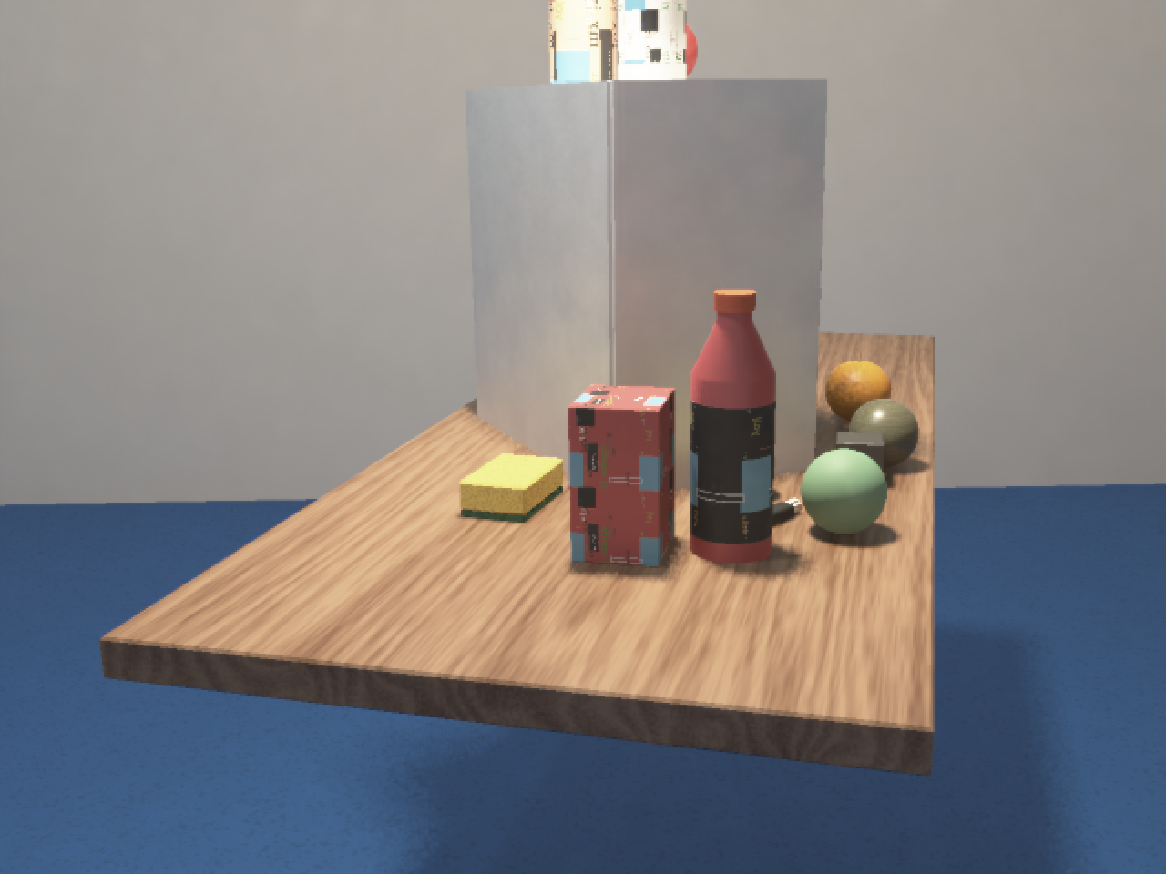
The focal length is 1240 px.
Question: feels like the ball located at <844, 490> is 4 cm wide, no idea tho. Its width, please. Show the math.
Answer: Distance ≈ 95.9 cm
Edge pixels: (802, 491), (886, 491)
Size in pixels = 886 − 802 = 84 px
Physical size = distance × size in pixels / focal length = 95.9 × 84 / 1240 = 6.5 cm
